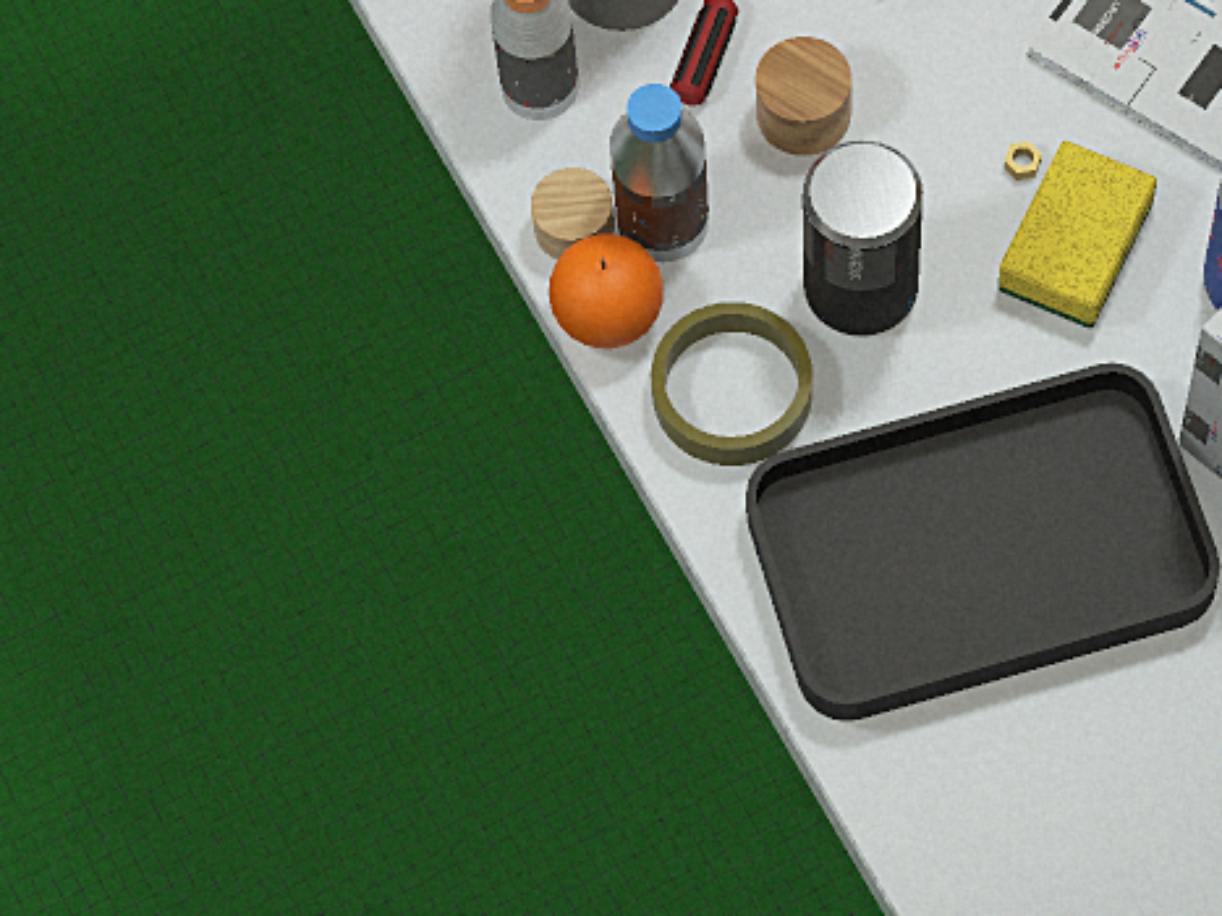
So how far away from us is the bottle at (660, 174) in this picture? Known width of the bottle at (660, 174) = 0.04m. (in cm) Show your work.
Physical size = 4.0 cm (given)
Edges: (614, 175), (705, 169)
Size in the image = sqrt((705 - 614)^2 + (175 - 169)^2) = 91 px
Focal length: about 3970 px
Distance = focal length * physical size / size in the image = 3970 * 4.0 / 91 = 174.5 cm
